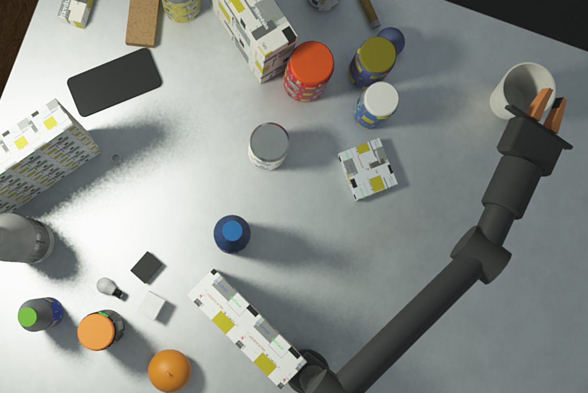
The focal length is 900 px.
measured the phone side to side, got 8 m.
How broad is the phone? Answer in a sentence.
8 m can't be right. It looks like about 8 centimetres.
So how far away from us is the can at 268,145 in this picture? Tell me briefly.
Somewhere near 147 centimetres.
